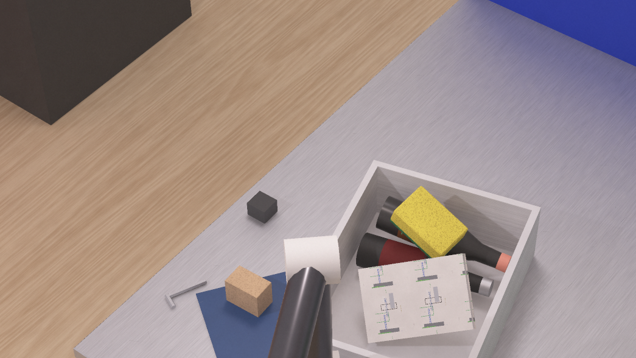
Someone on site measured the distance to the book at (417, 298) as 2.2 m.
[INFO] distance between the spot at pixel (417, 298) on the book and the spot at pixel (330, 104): 1.3 m.
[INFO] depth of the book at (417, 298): 2.2 m.
